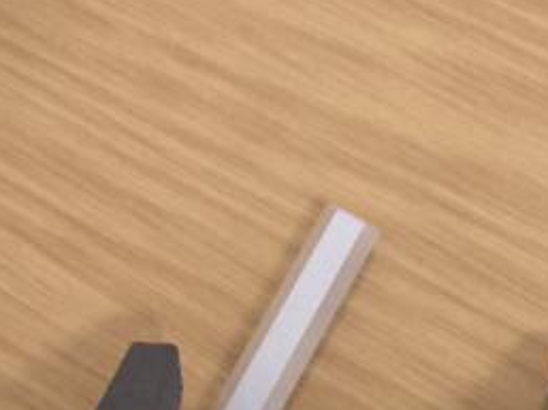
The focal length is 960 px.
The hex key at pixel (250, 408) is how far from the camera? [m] 0.141 m
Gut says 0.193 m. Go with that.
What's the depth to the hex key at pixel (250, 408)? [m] 0.141 m
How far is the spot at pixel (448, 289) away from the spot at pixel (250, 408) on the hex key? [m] 0.034 m
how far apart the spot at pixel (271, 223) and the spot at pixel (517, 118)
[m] 0.041 m
